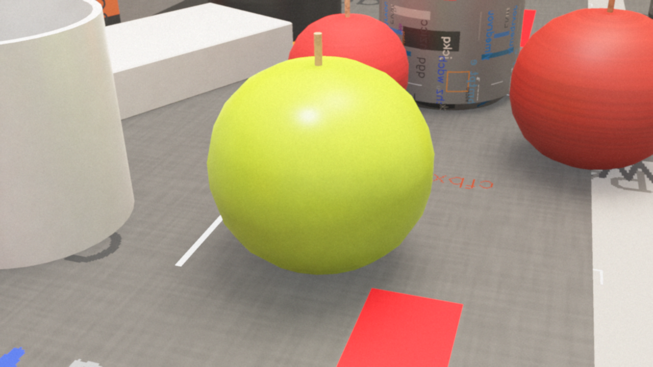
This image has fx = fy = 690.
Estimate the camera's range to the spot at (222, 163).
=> Approximately 21.4 cm
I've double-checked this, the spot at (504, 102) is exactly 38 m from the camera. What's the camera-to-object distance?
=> I think there's been a mix-up: it looks like 38 cm, not 38 m.
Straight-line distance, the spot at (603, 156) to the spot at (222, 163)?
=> Approximately 15.9 cm
